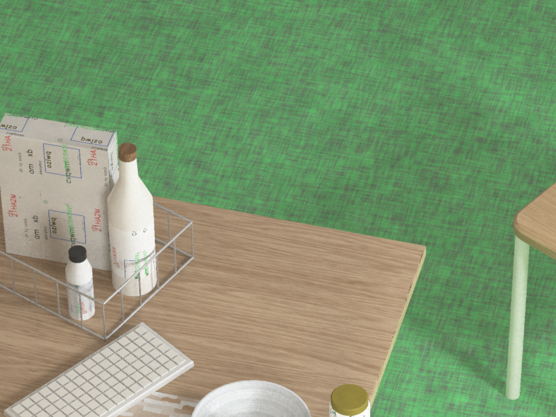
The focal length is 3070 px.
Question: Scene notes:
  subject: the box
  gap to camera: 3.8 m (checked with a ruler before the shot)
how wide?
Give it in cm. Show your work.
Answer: Depth = 380.0 cm (as stated)
Endpoints: (0, 187), (108, 196)
Size in the image = sqrt((108 - 0)^2 + (196 - 187)^2) = 108 px
True size = depth * size in the image / focal length = 380.0 * 108 / 3070 = 13.4 cm
